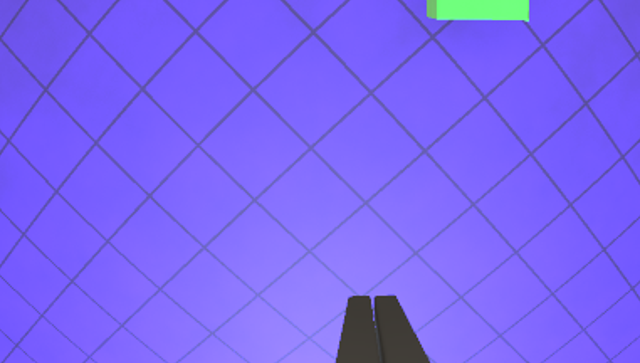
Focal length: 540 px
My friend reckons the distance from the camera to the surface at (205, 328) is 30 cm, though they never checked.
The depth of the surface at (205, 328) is 42 cm.
